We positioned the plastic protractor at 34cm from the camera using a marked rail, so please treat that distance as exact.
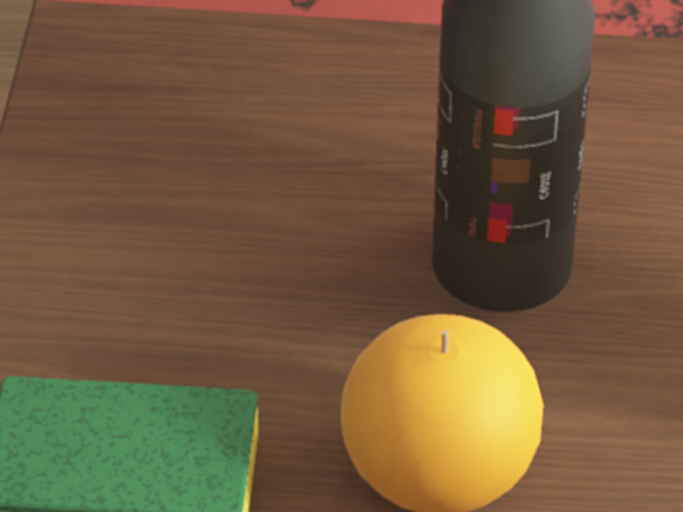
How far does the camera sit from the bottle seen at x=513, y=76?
Approximately 101.1cm
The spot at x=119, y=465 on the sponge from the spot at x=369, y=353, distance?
Approximately 10.5cm
